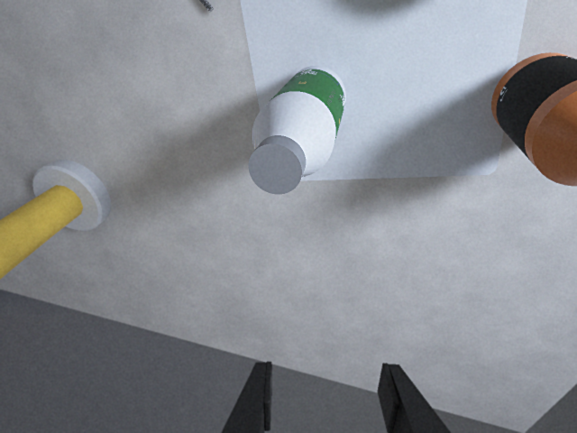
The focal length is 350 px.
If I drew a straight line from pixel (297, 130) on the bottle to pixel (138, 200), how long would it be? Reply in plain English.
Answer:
Close to 29.4cm.
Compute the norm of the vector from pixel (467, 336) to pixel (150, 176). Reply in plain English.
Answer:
Estimated: 42.4cm.
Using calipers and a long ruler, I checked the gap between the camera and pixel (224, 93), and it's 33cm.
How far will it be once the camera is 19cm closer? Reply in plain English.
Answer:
It works out to 14cm.
